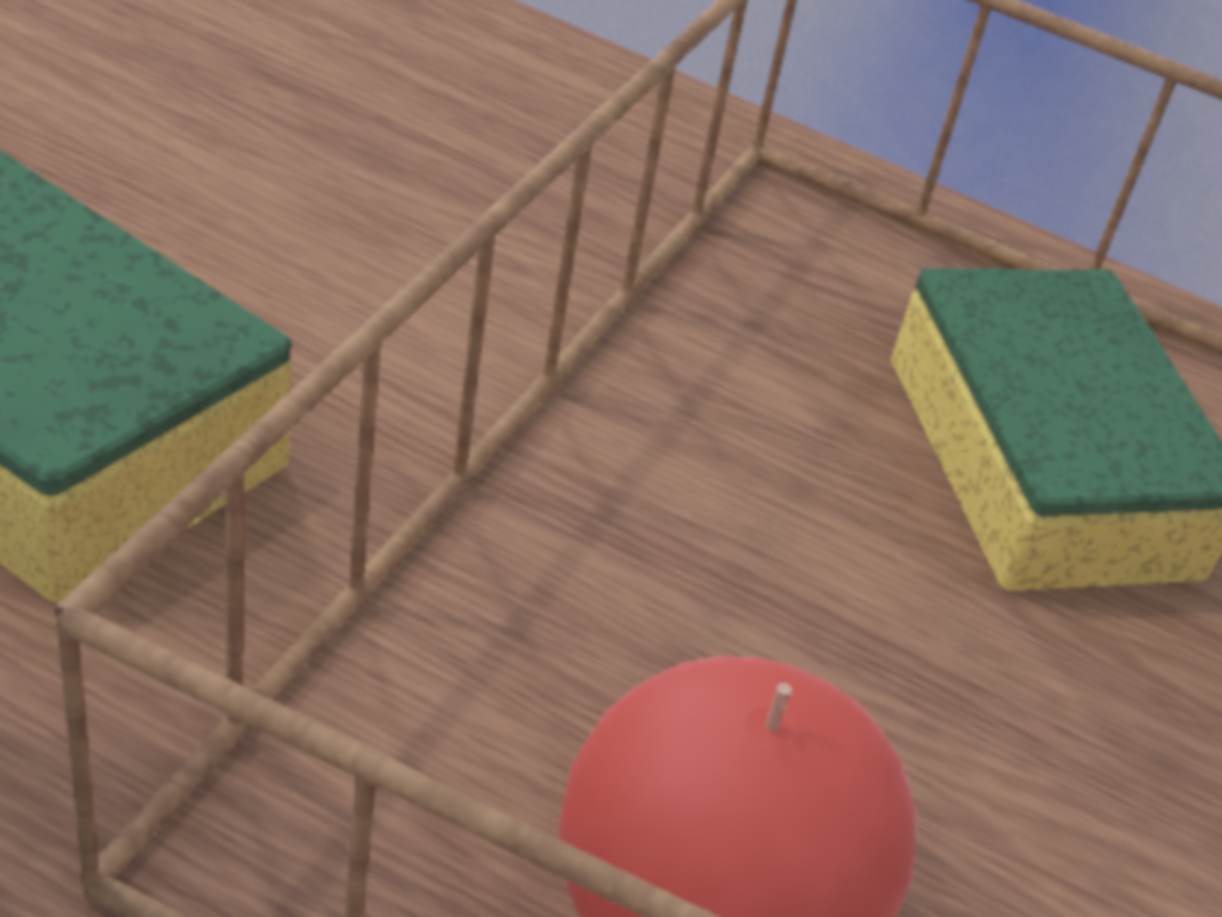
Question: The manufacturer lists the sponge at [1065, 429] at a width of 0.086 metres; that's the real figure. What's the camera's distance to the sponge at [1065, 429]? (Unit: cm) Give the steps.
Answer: Actual size = 8.6 cm (from the question)
Opposite edges: (951, 479), (1174, 370)
Size in the image = sqrt((1174 - 951)**2 + (479 - 370)**2) = 248 px
Focal length ~ 1830 px
Depth = focal length * actual size / size in the image = 1830 * 8.6 / 248 = 63.5 cm
